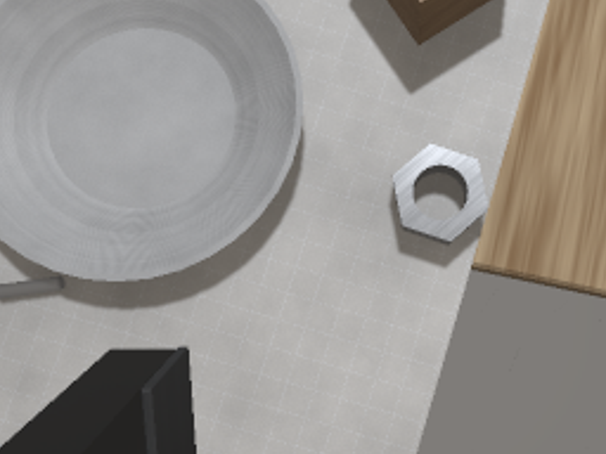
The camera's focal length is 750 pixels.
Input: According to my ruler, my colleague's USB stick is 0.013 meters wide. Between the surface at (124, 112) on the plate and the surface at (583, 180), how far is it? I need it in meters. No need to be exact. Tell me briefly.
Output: Around 0.21 meters.
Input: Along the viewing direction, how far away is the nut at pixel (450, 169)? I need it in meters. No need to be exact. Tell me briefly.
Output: 0.33 meters from the camera.
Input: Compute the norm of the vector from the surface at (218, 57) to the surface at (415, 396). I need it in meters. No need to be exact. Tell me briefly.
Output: It comes to 0.18 meters.
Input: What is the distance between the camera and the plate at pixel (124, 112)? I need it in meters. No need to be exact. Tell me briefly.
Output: Roughly 0.36 meters from the viewpoint.
